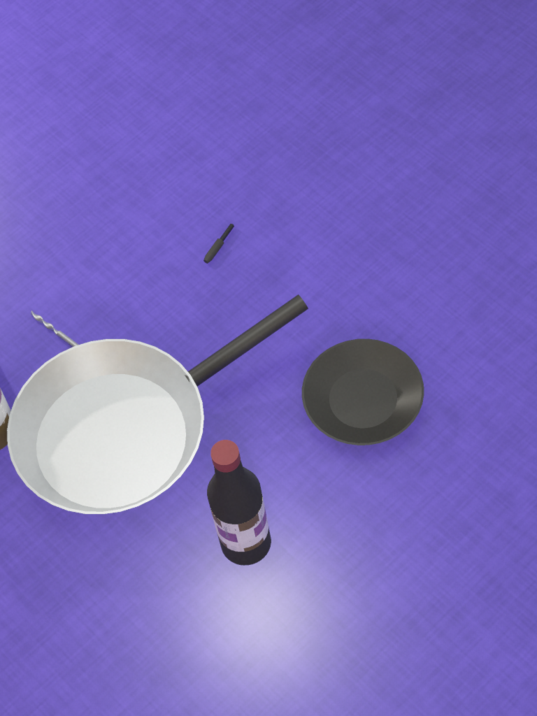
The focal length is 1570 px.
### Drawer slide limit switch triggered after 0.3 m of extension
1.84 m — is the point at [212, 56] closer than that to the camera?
No.

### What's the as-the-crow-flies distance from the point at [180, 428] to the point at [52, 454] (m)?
Approx. 0.16 m.

